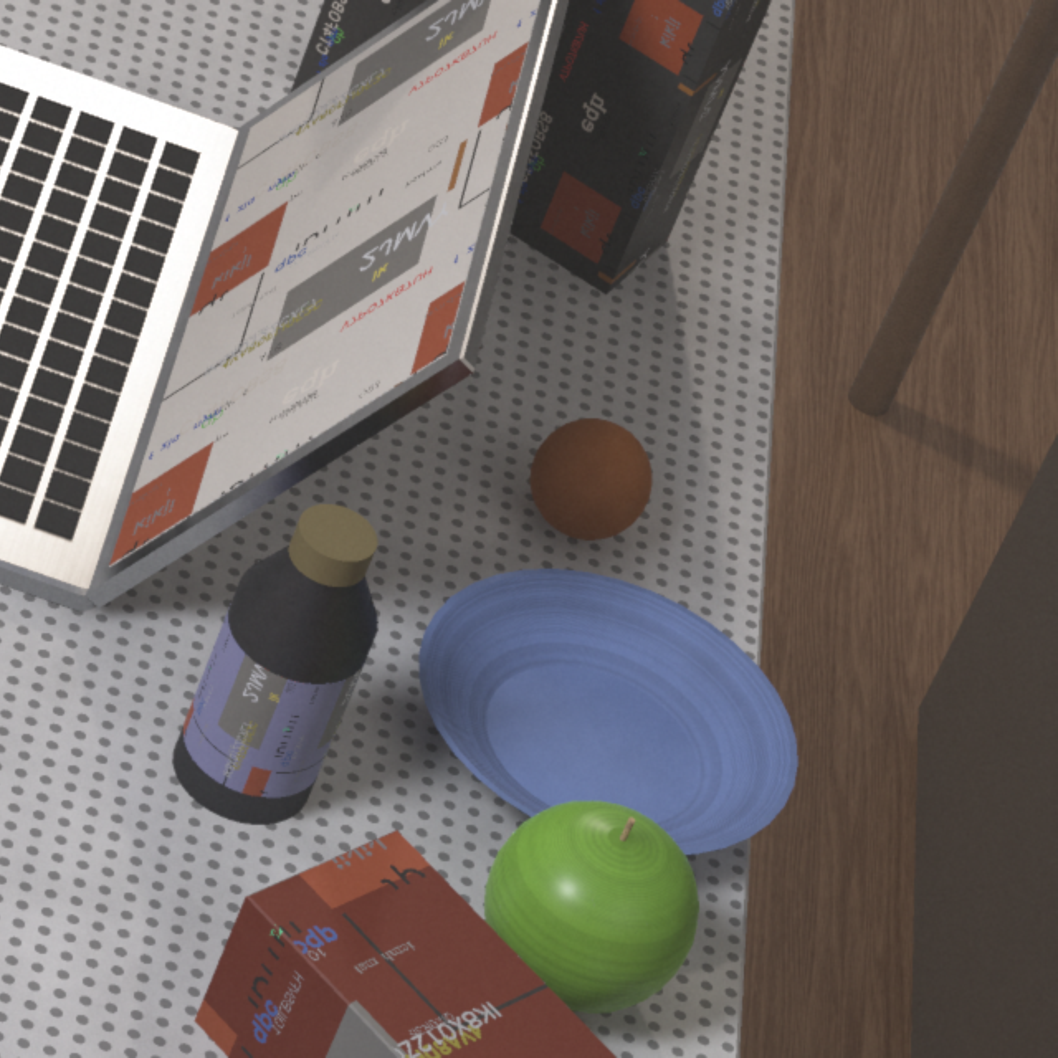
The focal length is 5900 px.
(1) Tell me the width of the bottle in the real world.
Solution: 0.05m
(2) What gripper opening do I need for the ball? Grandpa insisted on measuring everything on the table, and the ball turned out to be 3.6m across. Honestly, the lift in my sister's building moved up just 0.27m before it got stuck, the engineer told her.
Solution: About 0.05m, going by the photo. Is 3.6m a typo?
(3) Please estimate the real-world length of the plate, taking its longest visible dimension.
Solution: 0.15m
